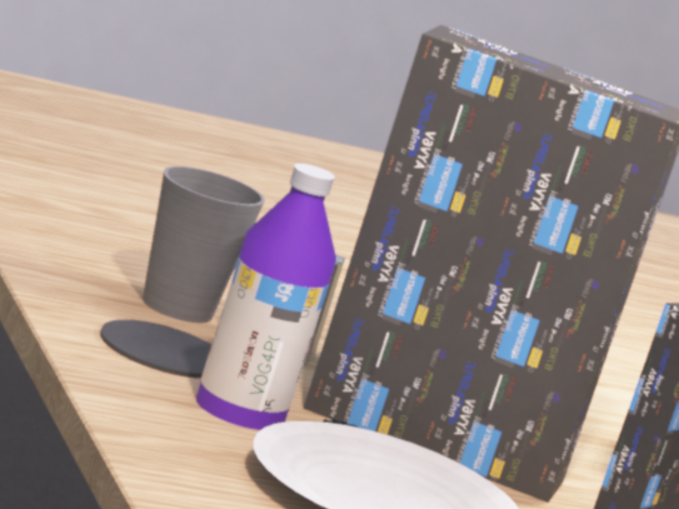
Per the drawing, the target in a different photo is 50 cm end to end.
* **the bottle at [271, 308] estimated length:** 20 cm
